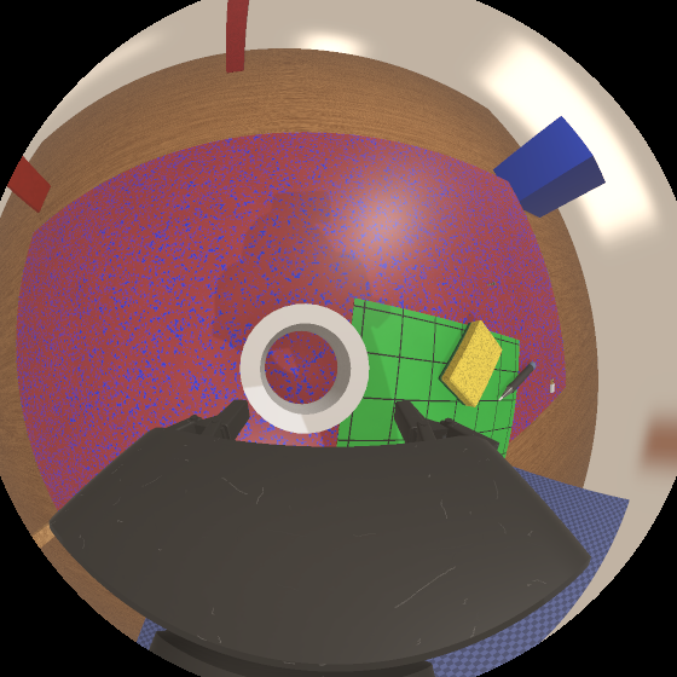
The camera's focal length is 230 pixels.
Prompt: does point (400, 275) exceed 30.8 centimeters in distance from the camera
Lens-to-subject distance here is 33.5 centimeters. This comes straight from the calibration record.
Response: yes

